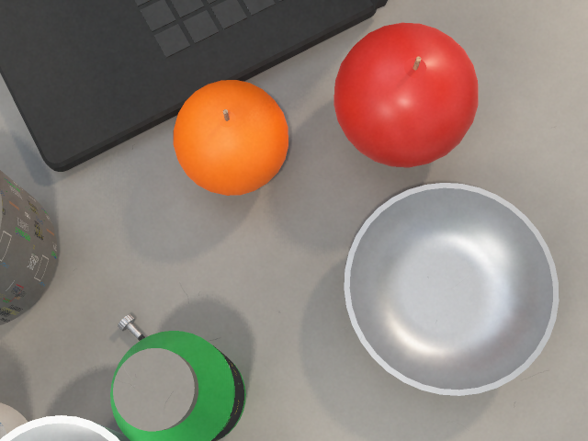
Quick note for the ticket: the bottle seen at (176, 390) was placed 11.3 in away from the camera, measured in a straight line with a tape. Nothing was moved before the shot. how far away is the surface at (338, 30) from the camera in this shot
Approx. 18.5 in

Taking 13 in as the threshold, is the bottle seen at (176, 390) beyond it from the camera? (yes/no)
No

